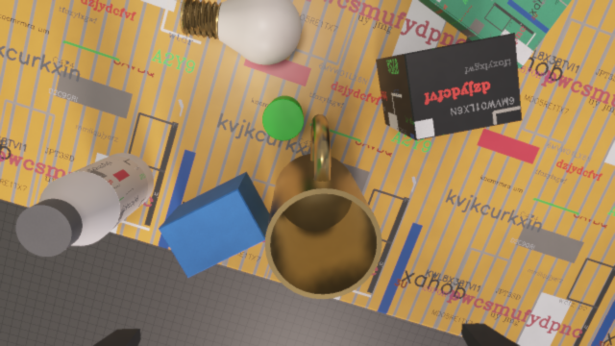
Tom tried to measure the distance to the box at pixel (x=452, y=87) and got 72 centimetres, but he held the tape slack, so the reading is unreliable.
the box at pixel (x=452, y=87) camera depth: 26 centimetres.
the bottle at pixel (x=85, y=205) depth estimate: 26 centimetres.
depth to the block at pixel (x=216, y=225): 31 centimetres.
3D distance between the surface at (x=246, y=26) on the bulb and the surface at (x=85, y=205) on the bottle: 15 centimetres.
